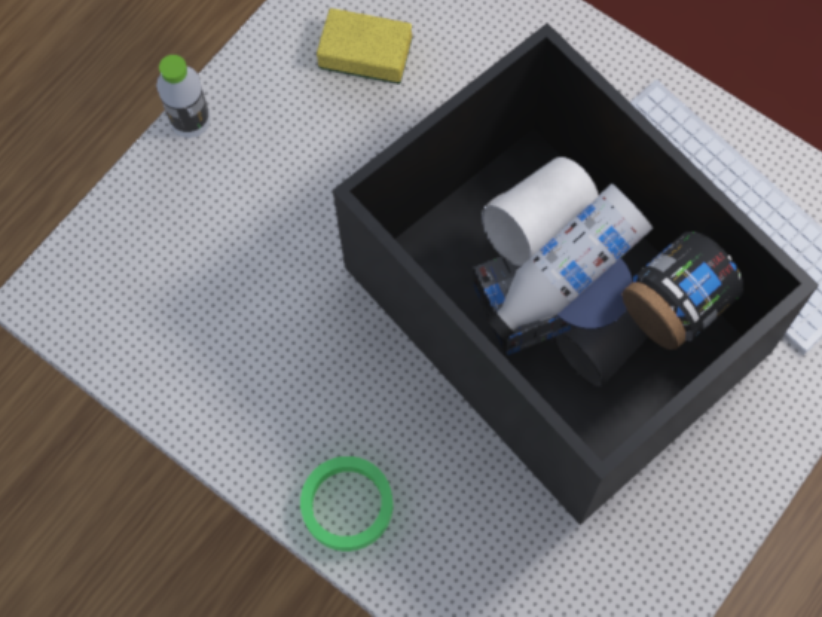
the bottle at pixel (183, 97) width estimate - 0.05 m
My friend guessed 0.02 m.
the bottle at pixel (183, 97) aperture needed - 0.05 m
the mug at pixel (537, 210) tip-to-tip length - 0.12 m
